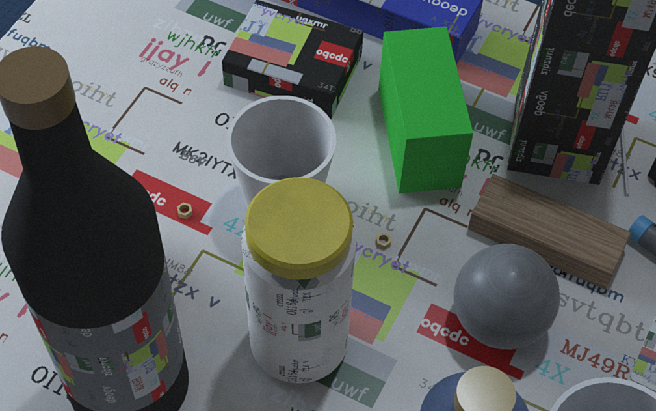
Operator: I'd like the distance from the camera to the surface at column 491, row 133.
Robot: Approximately 80.5 cm
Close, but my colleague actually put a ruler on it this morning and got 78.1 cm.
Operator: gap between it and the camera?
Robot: 78.1 cm
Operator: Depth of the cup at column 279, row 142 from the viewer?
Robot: Approximately 72.9 cm
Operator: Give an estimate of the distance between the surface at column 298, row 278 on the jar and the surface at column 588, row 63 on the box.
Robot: Approximately 23.3 cm
